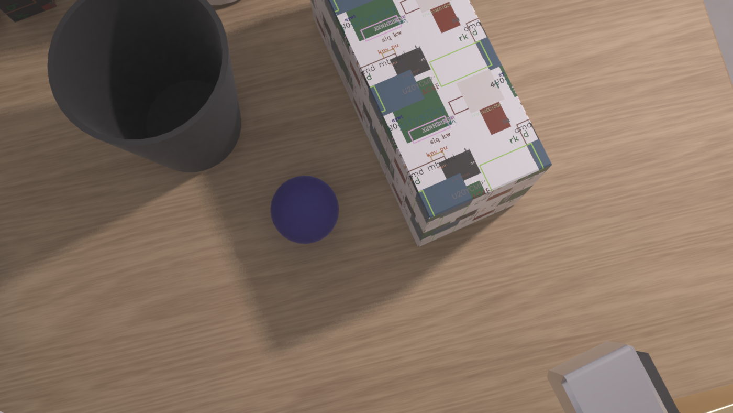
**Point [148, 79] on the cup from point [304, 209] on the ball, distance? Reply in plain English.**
Around 129 mm, point to point.

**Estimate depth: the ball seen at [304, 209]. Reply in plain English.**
Somewhere near 414 mm.

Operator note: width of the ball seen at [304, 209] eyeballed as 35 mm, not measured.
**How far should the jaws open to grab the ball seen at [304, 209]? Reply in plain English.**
Just about 38 mm.

